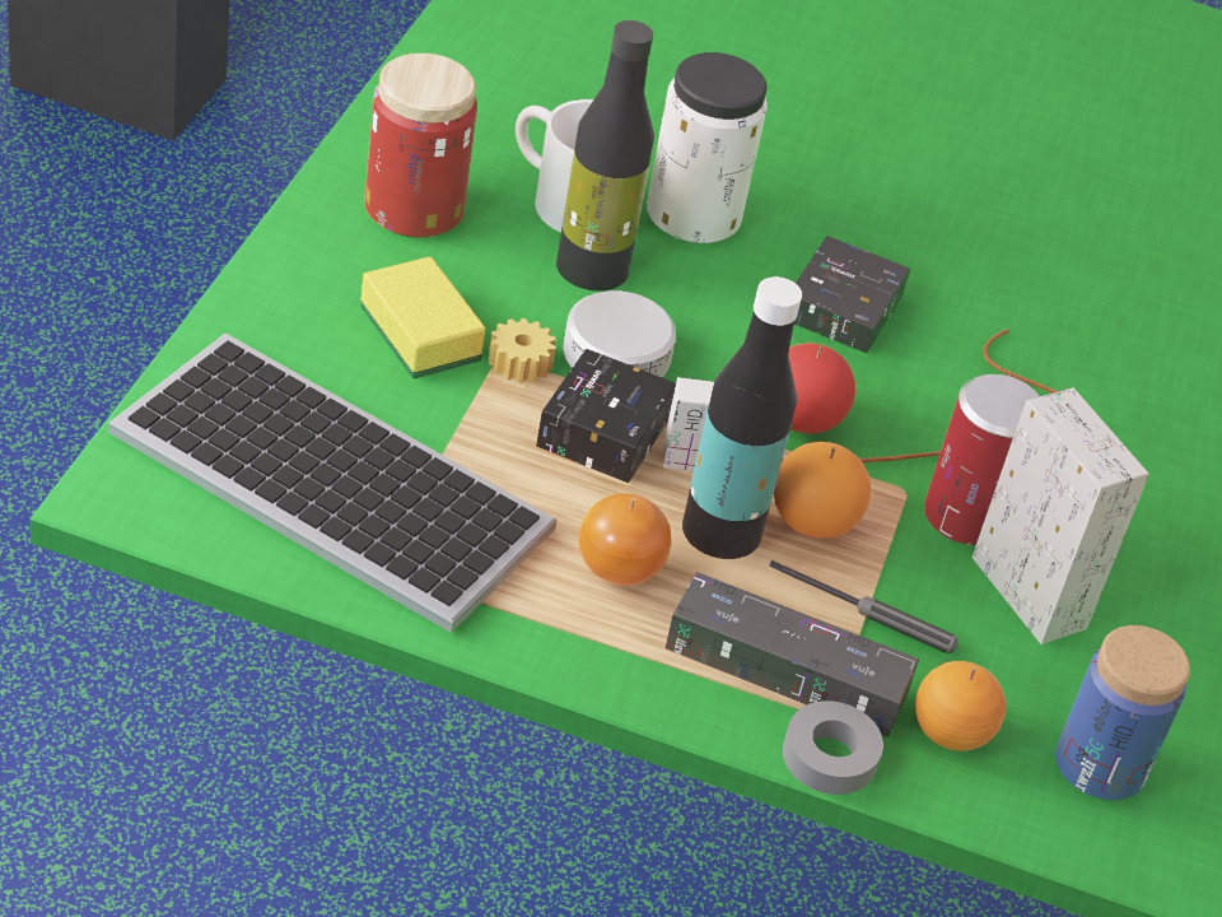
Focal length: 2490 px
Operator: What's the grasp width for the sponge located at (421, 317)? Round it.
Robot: 7 cm
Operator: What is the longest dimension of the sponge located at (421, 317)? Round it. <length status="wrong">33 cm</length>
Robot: 10 cm
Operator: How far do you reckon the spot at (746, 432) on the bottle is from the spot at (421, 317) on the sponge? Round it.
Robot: 31 cm
